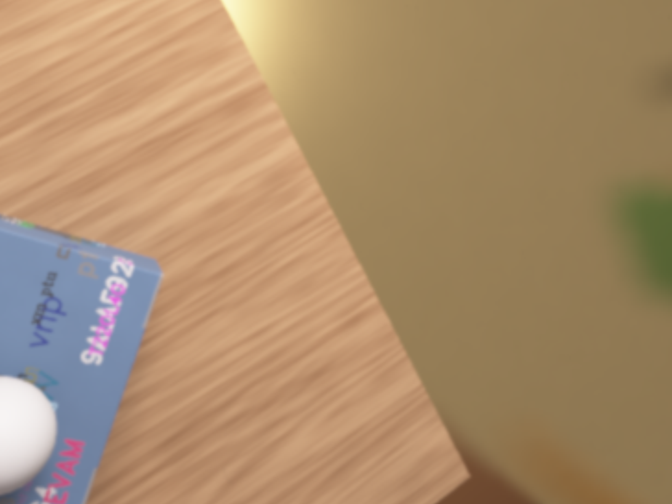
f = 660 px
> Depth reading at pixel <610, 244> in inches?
around 64.3 inches
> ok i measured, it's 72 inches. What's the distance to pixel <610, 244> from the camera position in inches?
72 inches
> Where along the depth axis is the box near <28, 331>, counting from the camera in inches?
around 15.5 inches
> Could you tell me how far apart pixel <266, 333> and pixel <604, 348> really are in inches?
around 63.1 inches
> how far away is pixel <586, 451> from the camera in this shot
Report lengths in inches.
around 75.3 inches
